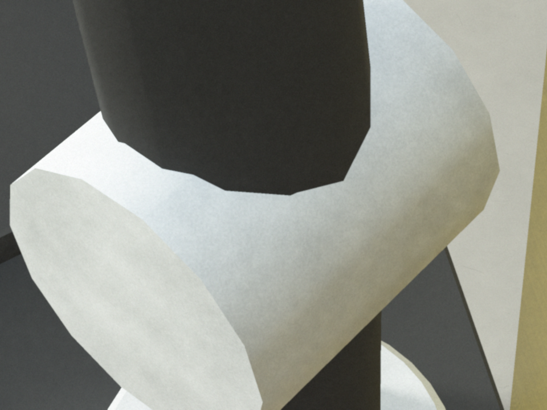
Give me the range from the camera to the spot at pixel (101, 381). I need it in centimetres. 73.3
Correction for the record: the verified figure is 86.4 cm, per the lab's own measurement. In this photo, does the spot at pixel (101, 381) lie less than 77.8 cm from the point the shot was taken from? Nope
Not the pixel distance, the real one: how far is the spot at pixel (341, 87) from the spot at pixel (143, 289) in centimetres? 9.3
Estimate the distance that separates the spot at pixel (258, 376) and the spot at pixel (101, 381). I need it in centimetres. 27.8
